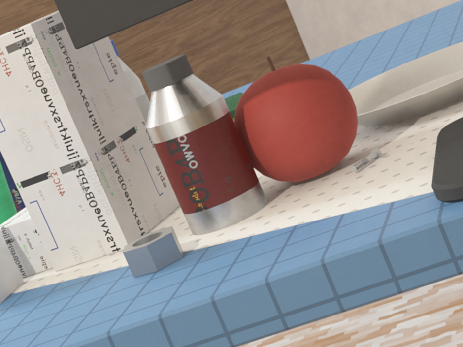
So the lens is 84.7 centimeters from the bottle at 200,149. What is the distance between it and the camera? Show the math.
Depth ~ 84.7 cm, as given
So the depth is 84.7 cm.
